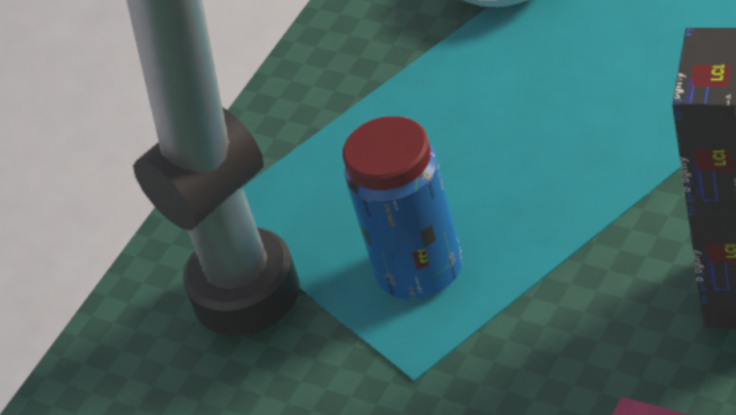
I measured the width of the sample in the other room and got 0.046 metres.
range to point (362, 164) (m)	1.41
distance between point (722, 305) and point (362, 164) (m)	0.25
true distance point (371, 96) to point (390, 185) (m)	0.24
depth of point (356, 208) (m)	1.44
